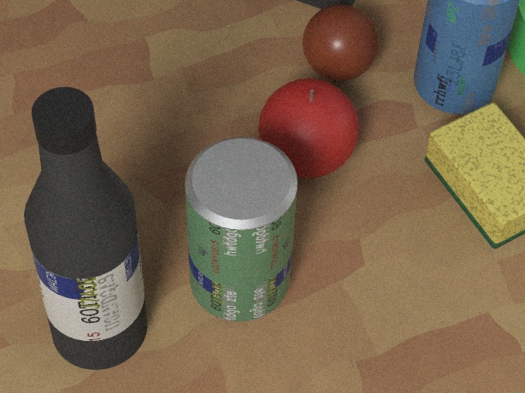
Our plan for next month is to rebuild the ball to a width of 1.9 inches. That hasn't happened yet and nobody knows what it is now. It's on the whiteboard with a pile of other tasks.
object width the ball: 2.2 inches.
